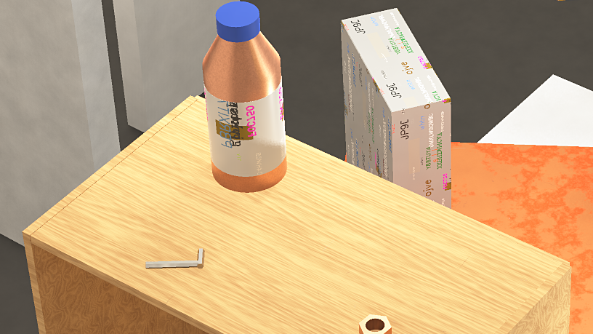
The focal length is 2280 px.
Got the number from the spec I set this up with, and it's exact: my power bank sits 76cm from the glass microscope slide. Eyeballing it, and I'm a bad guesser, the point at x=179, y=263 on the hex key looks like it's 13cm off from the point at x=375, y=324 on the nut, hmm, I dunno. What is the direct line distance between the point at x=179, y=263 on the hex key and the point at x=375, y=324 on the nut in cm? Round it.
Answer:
approx 15cm
